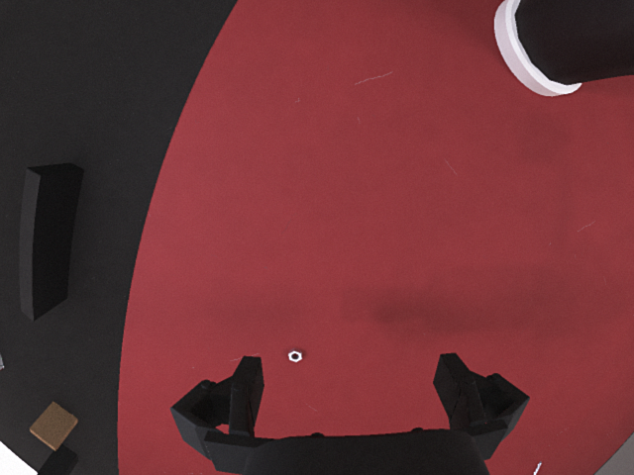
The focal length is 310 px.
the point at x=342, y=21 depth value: 171 mm.
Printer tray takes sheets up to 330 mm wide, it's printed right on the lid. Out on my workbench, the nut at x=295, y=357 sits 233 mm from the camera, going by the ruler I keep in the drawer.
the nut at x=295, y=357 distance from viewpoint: 233 mm.
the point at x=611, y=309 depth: 230 mm.
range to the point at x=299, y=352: 229 mm.
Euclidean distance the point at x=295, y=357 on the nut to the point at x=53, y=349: 2005 mm.
